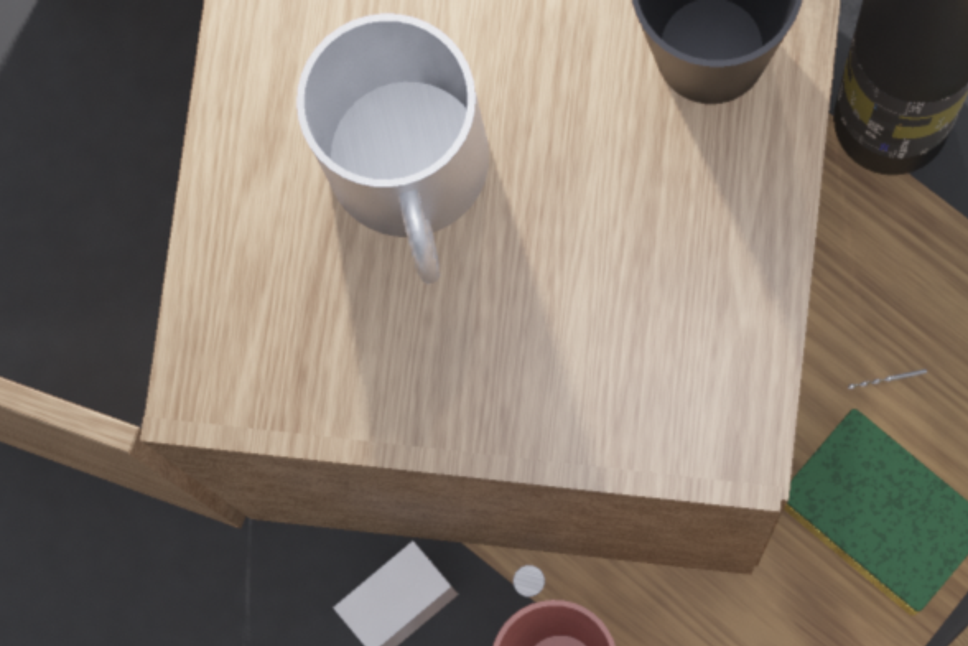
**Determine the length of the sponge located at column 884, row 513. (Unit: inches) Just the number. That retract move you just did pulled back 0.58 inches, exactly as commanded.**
4.4

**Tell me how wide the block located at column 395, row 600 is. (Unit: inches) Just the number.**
1.6

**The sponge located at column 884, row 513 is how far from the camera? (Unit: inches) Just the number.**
54

